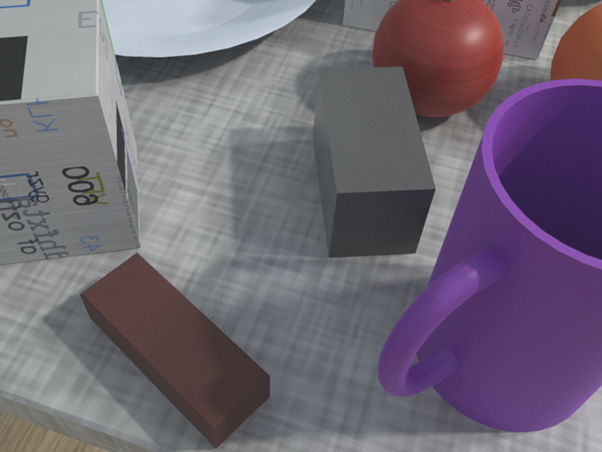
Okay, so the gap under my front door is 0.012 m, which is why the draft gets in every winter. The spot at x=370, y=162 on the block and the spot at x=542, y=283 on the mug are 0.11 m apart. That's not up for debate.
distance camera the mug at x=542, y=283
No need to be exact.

0.18 m

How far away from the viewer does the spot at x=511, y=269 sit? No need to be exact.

0.19 m

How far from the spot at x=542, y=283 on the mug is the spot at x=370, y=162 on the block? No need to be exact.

0.11 m

